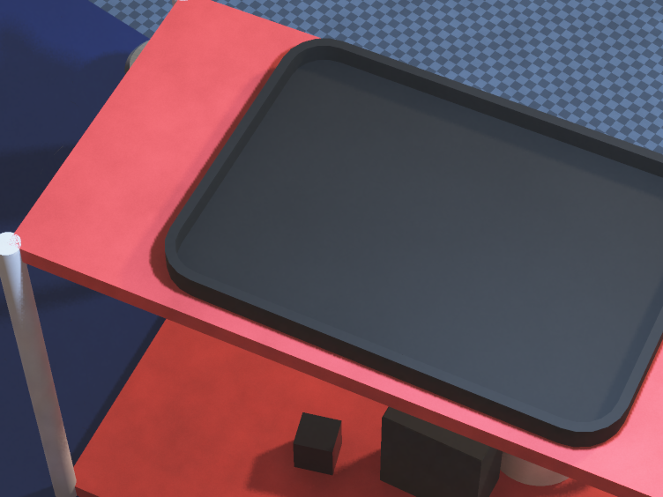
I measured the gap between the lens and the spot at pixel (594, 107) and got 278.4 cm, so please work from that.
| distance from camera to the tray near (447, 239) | 115.6 cm. |
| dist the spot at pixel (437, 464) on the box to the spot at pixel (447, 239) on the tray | 23.7 cm. |
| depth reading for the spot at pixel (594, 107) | 278.4 cm. |
